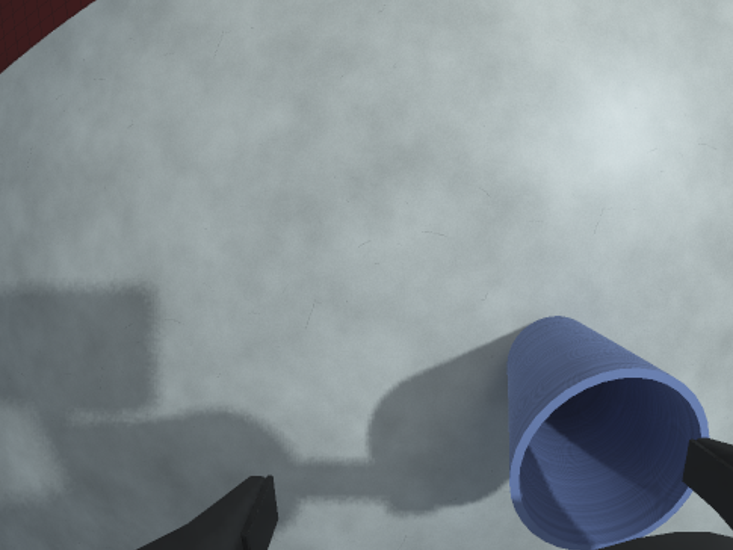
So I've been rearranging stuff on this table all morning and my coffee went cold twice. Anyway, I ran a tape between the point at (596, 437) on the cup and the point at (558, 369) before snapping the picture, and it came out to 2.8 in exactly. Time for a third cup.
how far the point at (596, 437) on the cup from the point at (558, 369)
2.8 in.
